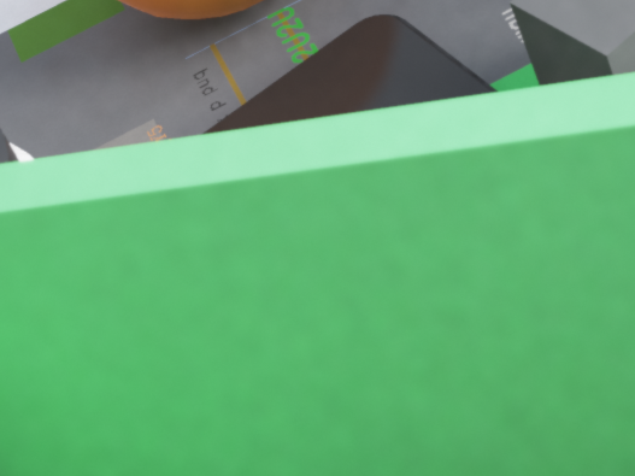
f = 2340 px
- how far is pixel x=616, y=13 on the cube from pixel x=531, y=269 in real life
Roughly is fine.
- 20 cm
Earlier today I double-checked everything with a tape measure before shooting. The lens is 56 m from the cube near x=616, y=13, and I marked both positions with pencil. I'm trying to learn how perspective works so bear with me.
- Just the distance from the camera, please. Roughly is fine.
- That 56 m doesn't fit this picture. I'd estimate 56 cm.
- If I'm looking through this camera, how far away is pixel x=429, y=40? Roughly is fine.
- 62 cm
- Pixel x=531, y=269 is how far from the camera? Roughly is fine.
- 37 cm
